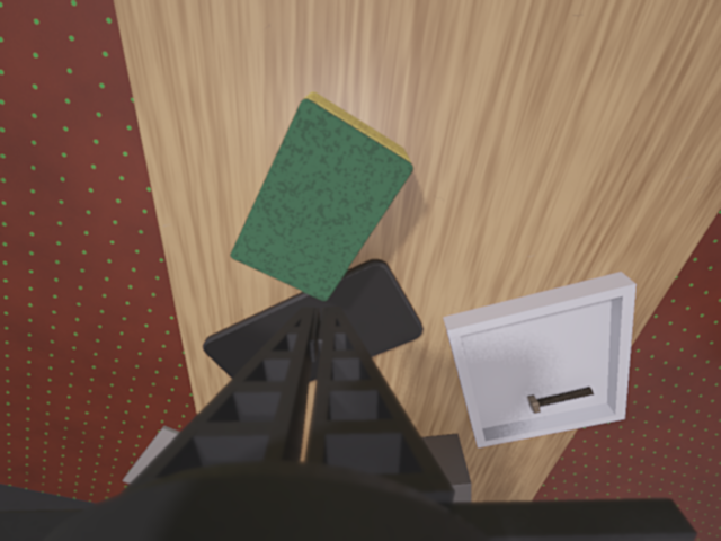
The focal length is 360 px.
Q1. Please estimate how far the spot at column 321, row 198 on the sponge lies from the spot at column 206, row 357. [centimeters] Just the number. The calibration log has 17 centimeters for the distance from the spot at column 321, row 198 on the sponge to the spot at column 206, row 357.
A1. 17

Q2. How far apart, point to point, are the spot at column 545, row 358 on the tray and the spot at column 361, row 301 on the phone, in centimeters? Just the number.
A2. 15

